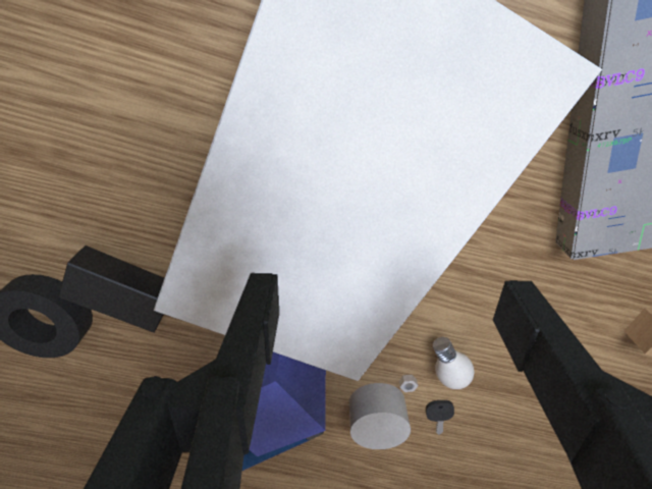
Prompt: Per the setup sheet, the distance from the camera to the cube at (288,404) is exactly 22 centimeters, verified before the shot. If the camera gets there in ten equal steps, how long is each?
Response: 2.2 centimeters

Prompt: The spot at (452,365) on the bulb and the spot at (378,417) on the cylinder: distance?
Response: 6.2 centimeters

